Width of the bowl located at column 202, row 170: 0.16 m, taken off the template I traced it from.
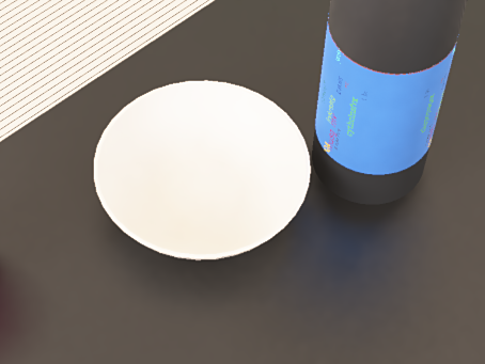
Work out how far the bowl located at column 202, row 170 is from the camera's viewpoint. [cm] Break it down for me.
True size ≈ 16.0 cm (as stated)
Edges: (94, 170), (310, 170)
Size in the image = 310 - 94 = 216 px
Focal length ≈ 1250 px
Depth = focal length × true size / size in the image = 1250 × 16.0 / 216 = 92.6 cm
